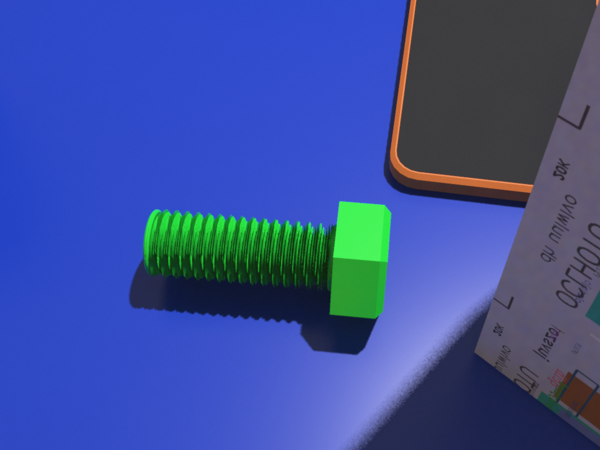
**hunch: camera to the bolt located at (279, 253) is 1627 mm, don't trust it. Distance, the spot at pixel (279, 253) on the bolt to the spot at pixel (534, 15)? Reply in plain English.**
Between the spot at pixel (279, 253) on the bolt and the spot at pixel (534, 15), the distance is 139 mm.

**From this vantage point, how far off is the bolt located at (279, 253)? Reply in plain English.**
The depth of the bolt located at (279, 253) is 229 mm.

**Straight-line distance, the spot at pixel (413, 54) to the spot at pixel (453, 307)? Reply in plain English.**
Going straight from the spot at pixel (413, 54) to the spot at pixel (453, 307) covers 95 mm.

